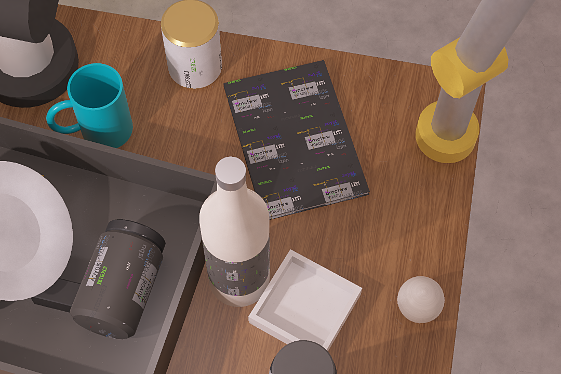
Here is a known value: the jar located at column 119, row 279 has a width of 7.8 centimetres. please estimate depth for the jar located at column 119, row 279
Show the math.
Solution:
Physical size = 7.8 cm (from the question)
Edges: (87, 266), (150, 291)
Size in the image = √((150 - 87)² + (291 - 266)²) = 68 px
Focal length ≈ 1030 px
Depth = focal length · physical size / size in the image = 1030 · 7.8 / 68 = 118.1 cm
